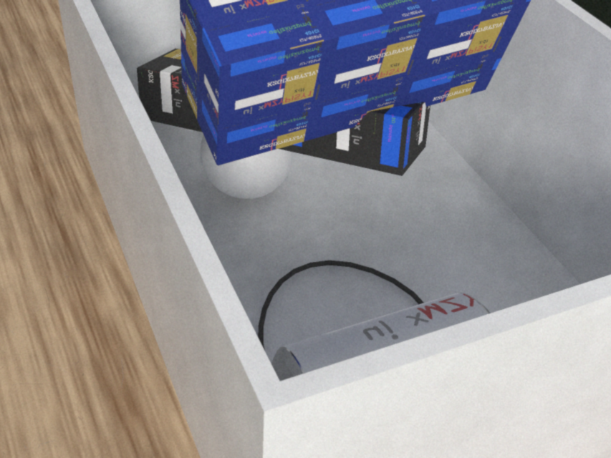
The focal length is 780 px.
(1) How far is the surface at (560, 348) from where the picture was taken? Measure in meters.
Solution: 0.329 meters
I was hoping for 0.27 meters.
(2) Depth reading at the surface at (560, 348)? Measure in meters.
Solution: 0.329 meters
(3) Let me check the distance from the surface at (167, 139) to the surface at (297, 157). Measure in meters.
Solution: 0.111 meters
